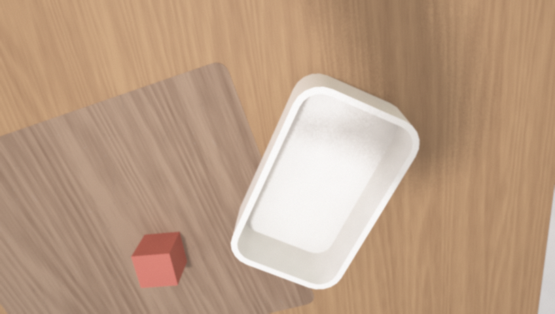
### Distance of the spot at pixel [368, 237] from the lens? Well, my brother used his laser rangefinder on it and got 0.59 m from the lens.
0.59 m

